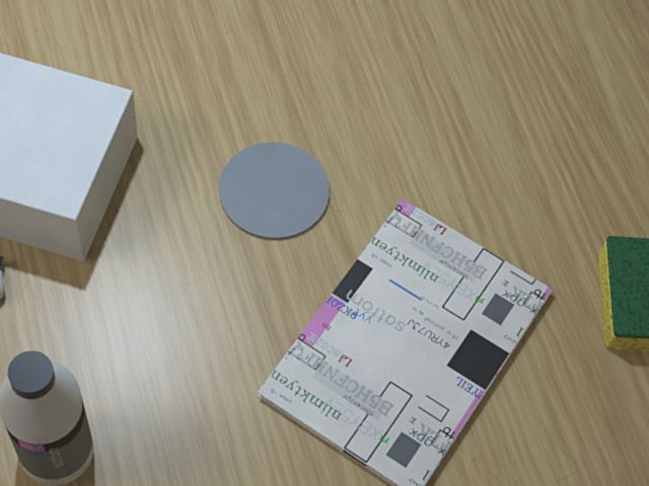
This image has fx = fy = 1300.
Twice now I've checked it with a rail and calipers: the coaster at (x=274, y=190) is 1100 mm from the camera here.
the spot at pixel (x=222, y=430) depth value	1002 mm
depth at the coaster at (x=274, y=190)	1100 mm
